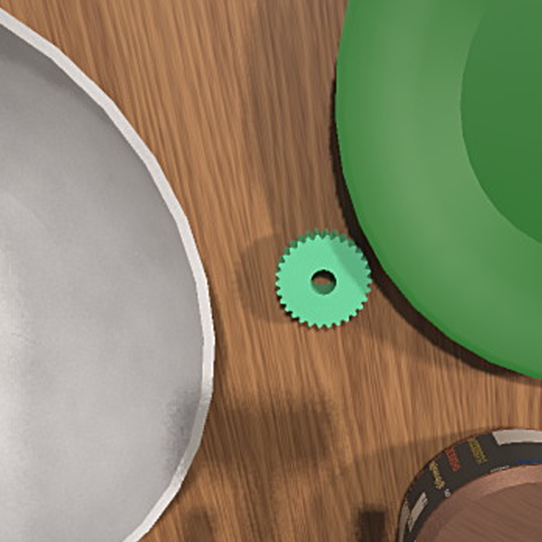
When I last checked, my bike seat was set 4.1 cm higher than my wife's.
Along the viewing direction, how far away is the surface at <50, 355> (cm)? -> I'd estimate 25.3 cm.
